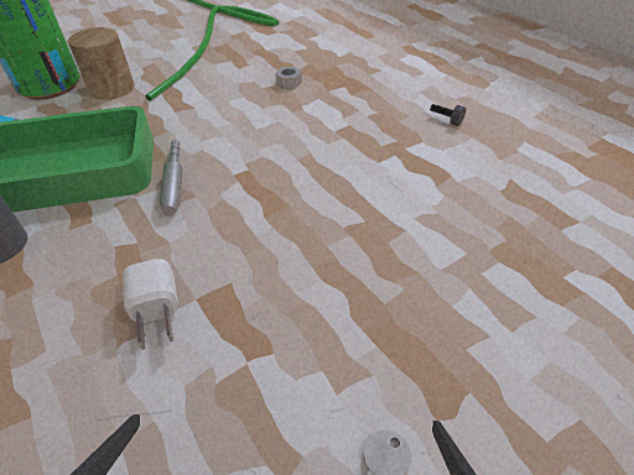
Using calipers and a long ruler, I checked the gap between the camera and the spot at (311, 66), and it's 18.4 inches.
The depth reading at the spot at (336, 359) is 9.4 inches.
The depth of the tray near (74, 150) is 14.5 inches.
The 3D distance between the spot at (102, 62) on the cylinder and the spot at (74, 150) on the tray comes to 3.7 inches.
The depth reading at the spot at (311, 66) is 18.4 inches.
